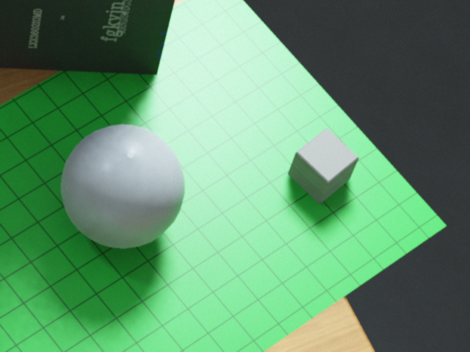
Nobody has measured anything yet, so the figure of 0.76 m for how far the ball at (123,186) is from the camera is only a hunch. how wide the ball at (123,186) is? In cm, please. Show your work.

Distance from the camera ≈ 104.0 cm
Opposite edges: (63, 170), (182, 202)
Apparent size = √((182 − 63)² + (202 − 170)²) = 123 px
Focal length ≈ 1950 px
Real size = distance from the camera × apparent size / focal length = 104.0 × 123 / 1950 = 6.6 cm
